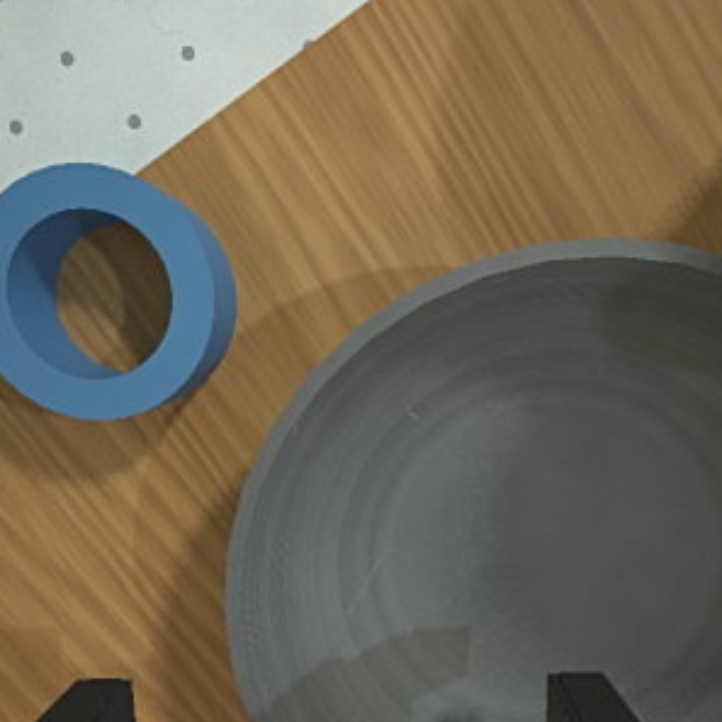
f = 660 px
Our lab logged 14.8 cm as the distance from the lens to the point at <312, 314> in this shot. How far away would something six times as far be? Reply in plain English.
Going by the figure you gave, it's 88.8 cm.

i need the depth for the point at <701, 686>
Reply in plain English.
Along the camera's viewing axis, the point at <701, 686> is 13.8 cm out.

